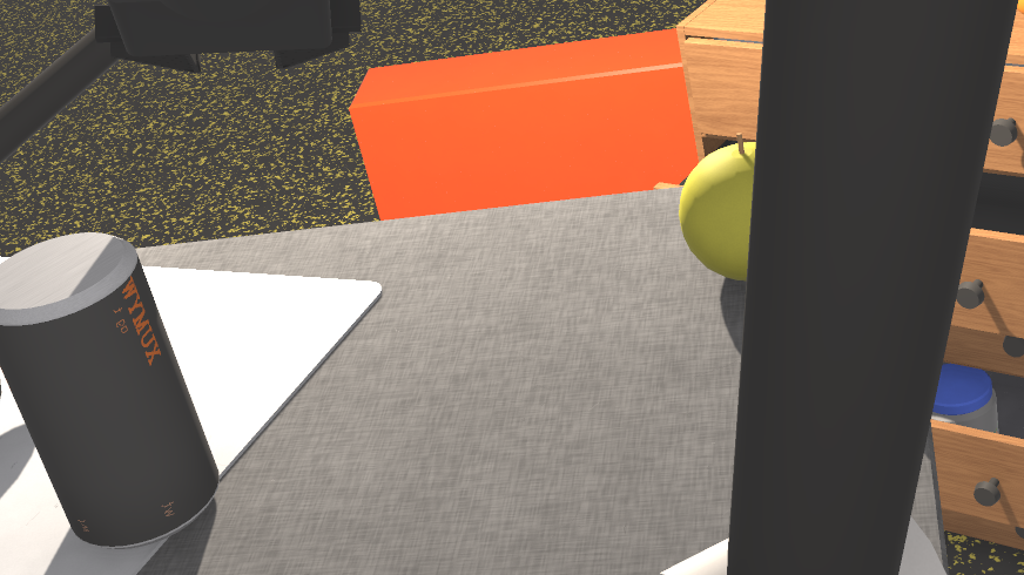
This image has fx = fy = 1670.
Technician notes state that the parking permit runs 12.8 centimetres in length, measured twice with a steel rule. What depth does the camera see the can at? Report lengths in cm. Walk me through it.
Actual size ≈ 13.4 cm
Edges: (39, 242), (166, 538)
Size in pixels = √((166 − 39)² + (538 − 242)²) = 322 px
Depth = focal length × actual size / size in pixels = 1670 × 13.4 / 322 = 69.5 cm
